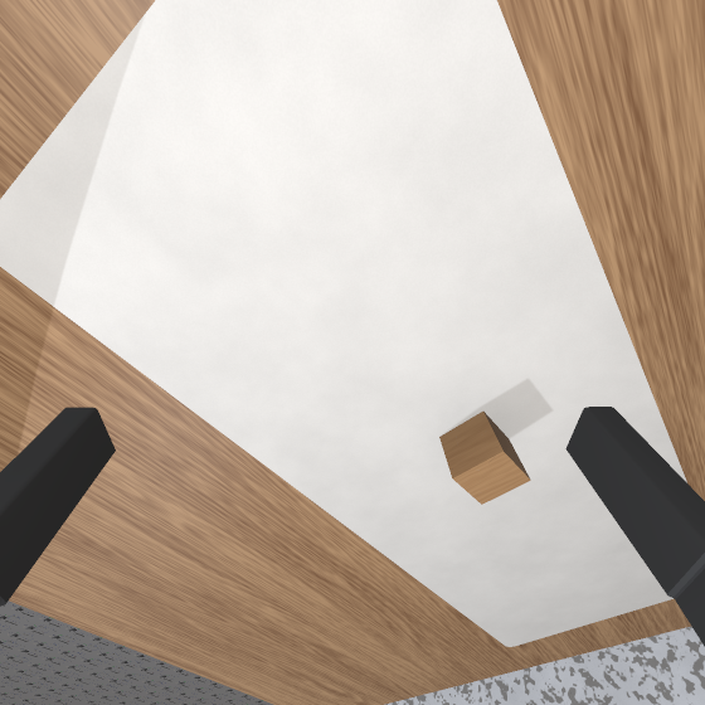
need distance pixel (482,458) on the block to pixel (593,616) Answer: 34 cm
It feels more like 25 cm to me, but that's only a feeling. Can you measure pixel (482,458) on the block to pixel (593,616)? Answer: 34 cm
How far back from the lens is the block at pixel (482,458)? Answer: 21 cm
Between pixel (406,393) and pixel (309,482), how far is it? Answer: 10 cm
